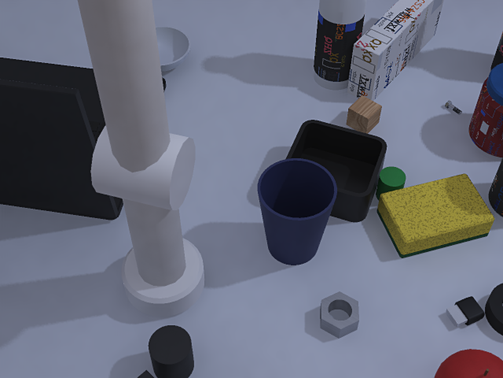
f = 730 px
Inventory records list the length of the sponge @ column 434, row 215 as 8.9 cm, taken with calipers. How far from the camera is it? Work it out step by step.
True span = 8.9 cm (your figure)
Edge pixels: (385, 227), (484, 202)
Span in the image = √((484 - 385)² + (227 - 202)²) = 102 px
Depth = focal length · true span / span in the image = 730 · 8.9 / 102 = 63.7 cm
